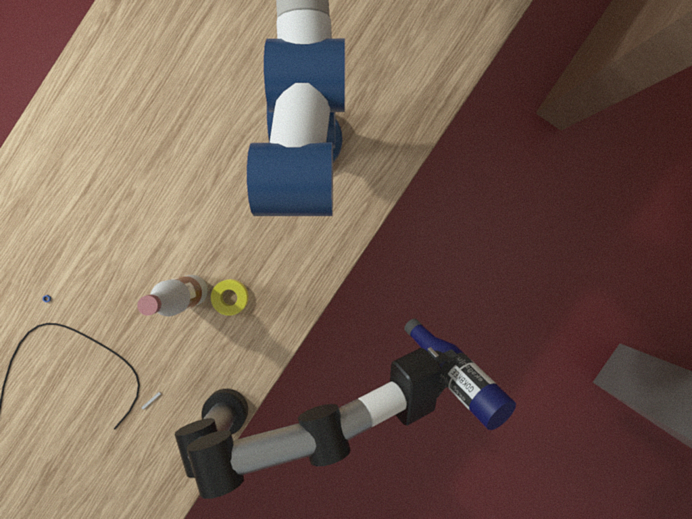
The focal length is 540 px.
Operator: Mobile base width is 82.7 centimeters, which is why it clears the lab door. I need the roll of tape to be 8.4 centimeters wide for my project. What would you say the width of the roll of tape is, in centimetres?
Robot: That'd be about 7 centimeters.
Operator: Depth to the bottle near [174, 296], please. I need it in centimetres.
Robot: Roughly 86.2 centimeters.
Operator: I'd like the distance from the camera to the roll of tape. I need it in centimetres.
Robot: Close to 101 centimeters.
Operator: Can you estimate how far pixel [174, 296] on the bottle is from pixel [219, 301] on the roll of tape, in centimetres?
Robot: That's roughly 15.4 centimeters.
